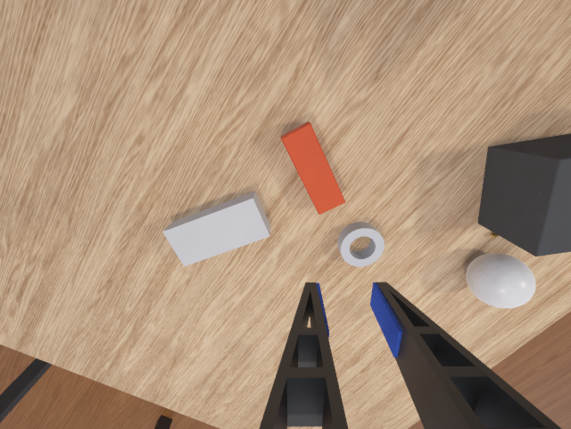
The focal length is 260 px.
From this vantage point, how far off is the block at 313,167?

271 mm

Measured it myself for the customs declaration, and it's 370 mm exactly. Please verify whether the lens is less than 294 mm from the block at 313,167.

No

